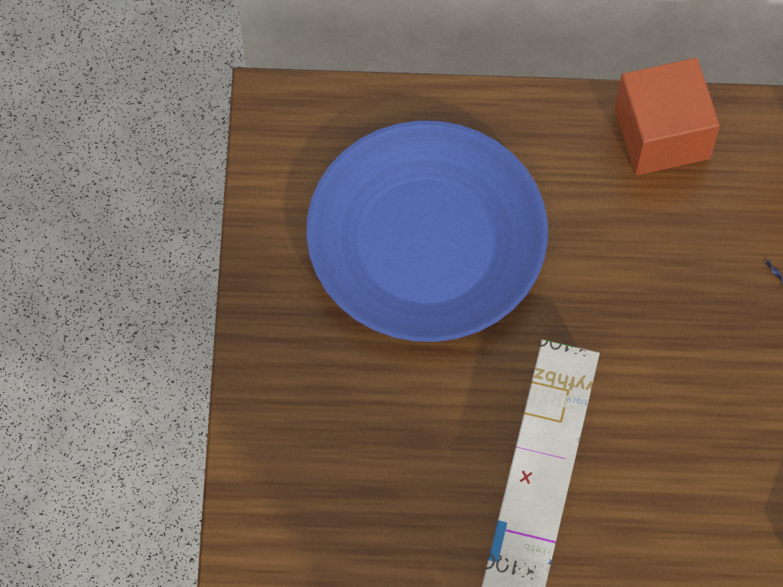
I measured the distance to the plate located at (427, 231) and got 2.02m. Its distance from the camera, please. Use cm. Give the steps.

Distance ≈ 202.0 cm (as stated)
So the depth is 202.0 cm.
